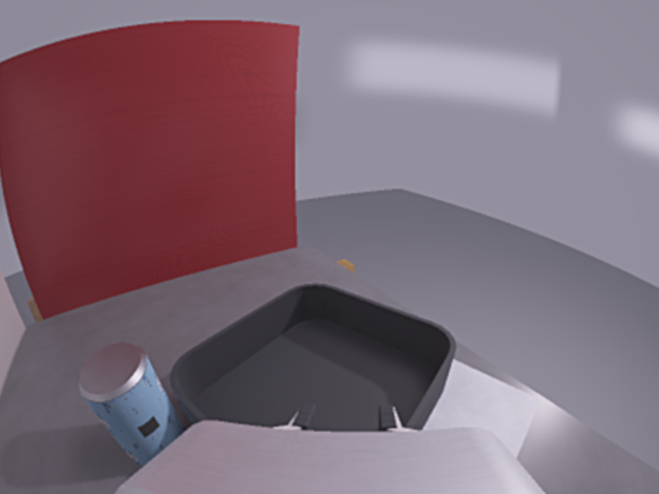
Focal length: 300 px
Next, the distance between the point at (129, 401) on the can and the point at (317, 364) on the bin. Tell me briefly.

Roughly 22.8 cm.

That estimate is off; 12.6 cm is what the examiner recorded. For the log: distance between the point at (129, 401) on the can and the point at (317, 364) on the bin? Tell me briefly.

I get 12.6 cm.

